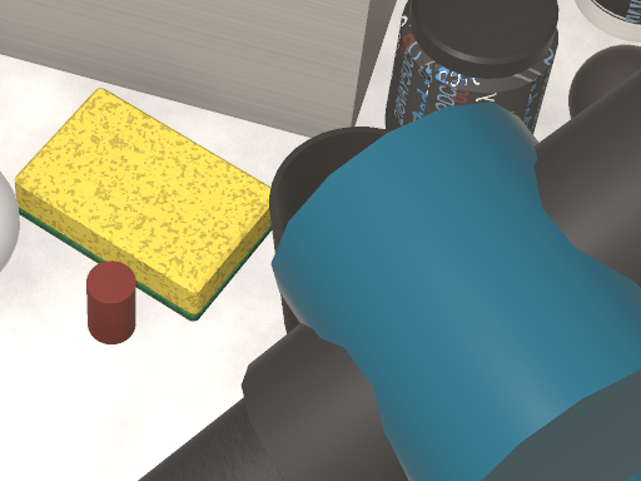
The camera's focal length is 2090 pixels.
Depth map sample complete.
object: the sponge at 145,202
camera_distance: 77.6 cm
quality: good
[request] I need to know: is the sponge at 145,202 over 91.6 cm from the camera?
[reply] No.
